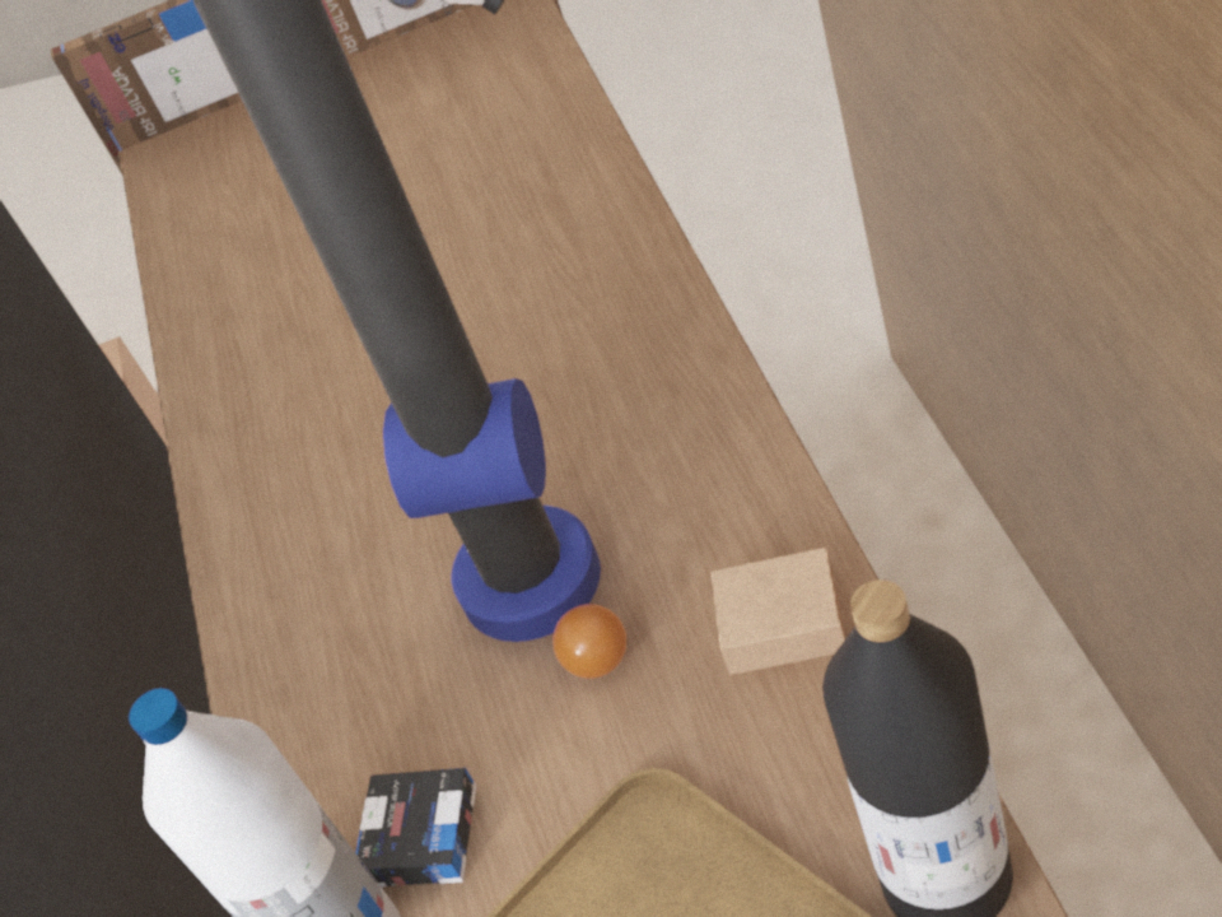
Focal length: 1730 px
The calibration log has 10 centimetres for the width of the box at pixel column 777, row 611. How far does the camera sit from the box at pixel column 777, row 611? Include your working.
Real size ≈ 10.0 cm (your figure)
Edges: (718, 623), (836, 599)
Apparent size = √((836 − 718)² + (623 − 599)²) = 120 px
Depth = focal length × real size / apparent size = 1730 × 10.0 / 120 = 144.2 cm
